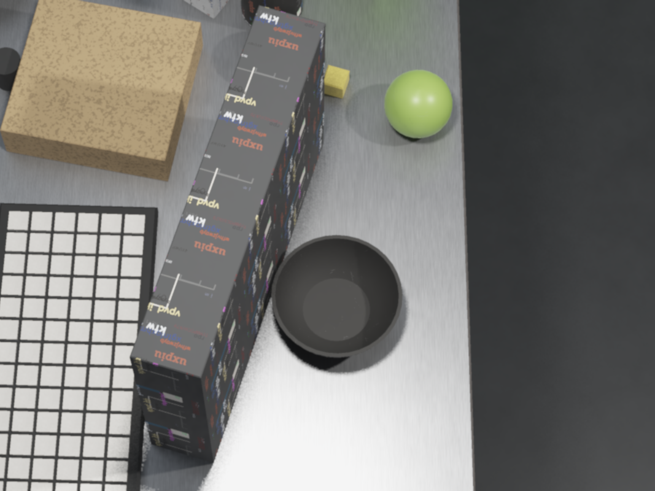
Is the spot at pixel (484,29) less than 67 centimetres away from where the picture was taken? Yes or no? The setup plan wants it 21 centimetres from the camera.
no
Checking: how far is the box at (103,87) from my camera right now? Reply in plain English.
It's roughly 160 centimetres from the lens.
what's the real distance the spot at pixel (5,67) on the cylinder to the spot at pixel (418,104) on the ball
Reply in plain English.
About 35 centimetres.
